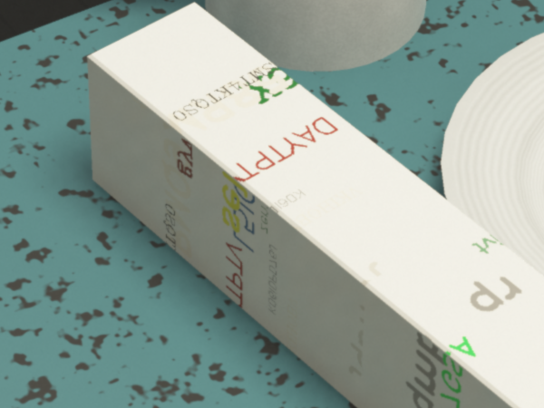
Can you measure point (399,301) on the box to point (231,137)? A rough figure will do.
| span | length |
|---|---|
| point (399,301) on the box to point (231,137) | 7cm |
Straight line: 7cm.
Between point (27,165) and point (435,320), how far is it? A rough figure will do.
It comes to 15cm.
